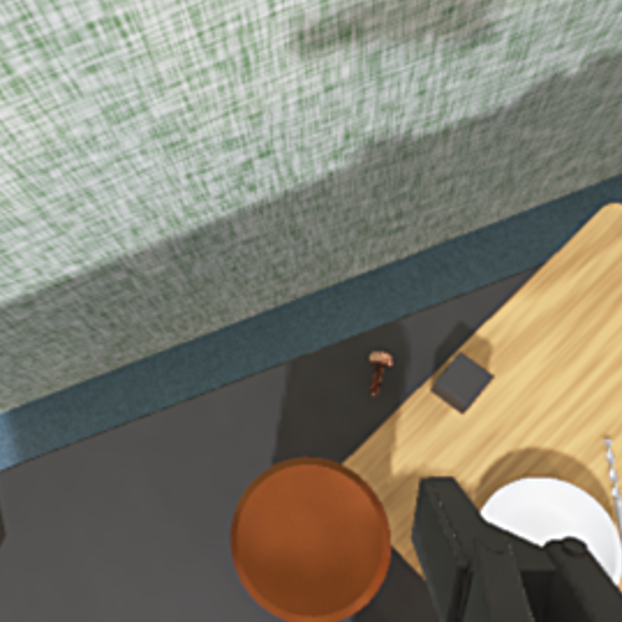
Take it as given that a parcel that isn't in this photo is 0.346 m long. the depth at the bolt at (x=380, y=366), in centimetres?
38.6 cm
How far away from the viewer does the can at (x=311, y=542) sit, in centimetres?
25.4 cm
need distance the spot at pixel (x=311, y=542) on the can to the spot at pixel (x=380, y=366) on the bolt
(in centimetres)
15.5 cm
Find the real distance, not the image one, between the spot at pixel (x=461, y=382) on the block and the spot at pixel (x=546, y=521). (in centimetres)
9.6 cm
